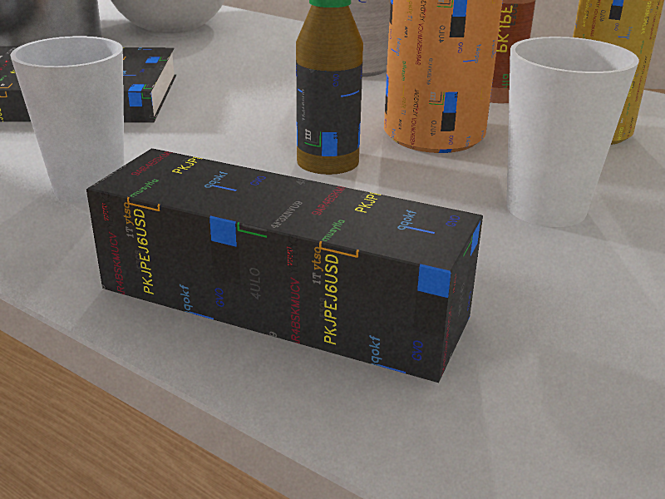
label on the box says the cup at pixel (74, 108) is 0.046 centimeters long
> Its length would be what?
Roughly 11.5 centimeters. The 0.046 centimeters figure must have the wrong number or unit.
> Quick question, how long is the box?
about 21.1 centimeters
